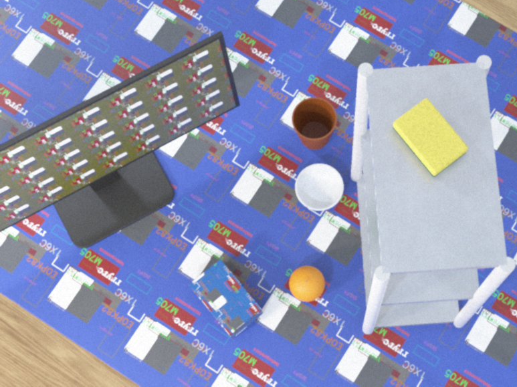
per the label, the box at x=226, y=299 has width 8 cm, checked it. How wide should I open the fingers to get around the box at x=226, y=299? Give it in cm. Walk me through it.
Physical size = 8.0 cm (given)
So the width is 8.0 cm.
